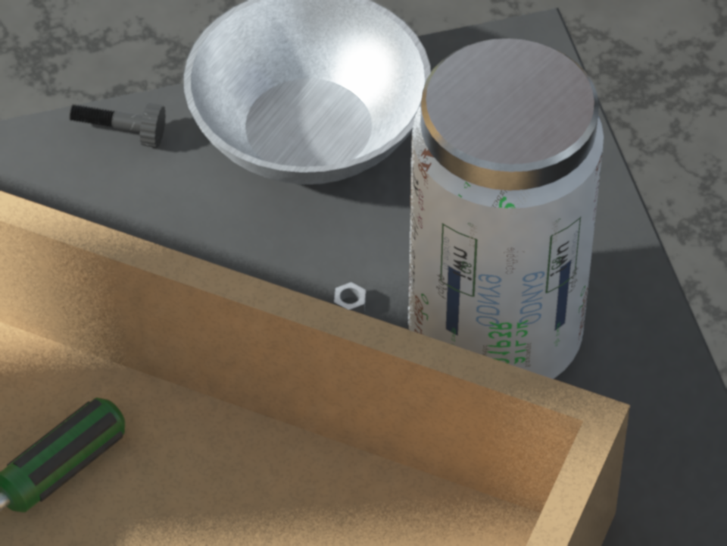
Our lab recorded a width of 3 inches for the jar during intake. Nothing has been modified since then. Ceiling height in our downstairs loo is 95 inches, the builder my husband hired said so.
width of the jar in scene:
3 inches.
